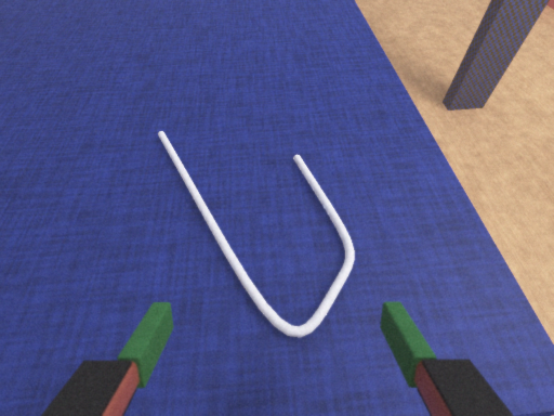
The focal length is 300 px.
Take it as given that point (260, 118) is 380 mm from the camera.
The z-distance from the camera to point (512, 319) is 231 mm.
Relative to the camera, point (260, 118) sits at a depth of 380 mm.
